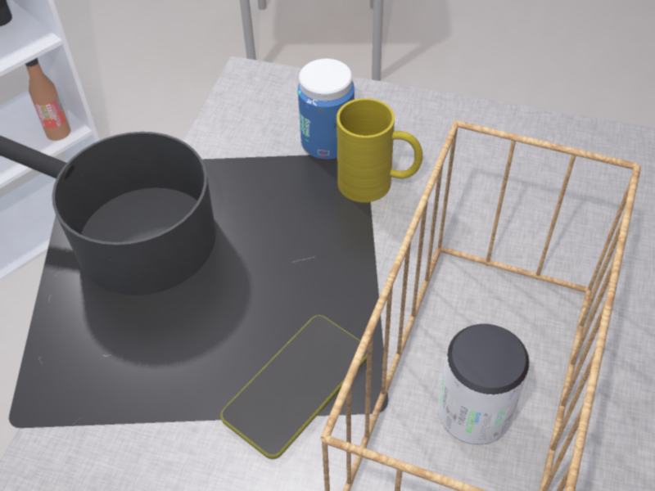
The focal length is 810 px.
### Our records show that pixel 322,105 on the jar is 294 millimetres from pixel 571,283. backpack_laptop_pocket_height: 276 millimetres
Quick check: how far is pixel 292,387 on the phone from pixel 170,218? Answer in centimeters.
23.3 cm

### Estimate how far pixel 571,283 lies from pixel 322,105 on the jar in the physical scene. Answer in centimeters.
29.4 cm

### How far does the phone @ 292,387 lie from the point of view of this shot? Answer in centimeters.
69.1 cm

